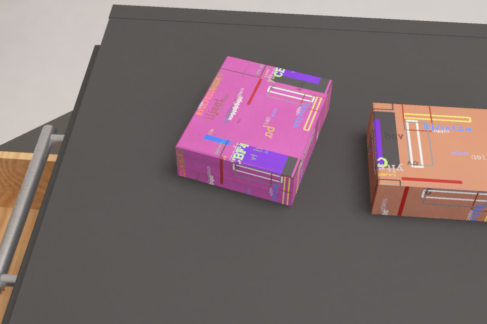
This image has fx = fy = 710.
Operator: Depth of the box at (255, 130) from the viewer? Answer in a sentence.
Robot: That's 16.4 inches.
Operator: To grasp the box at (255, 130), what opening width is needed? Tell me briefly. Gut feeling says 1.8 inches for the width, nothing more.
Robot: roughly 2.9 inches
